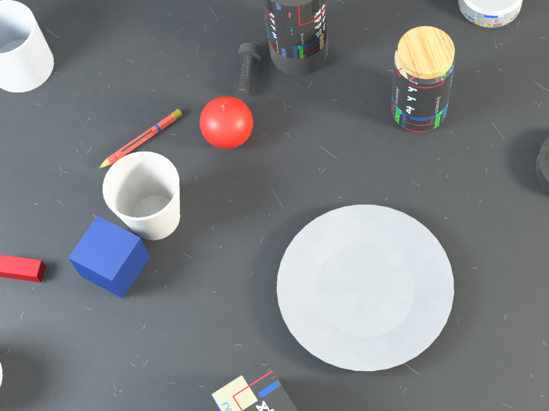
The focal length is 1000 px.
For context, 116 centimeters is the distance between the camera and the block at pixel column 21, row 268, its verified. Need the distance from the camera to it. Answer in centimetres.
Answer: 116
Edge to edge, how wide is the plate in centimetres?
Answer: 20.3
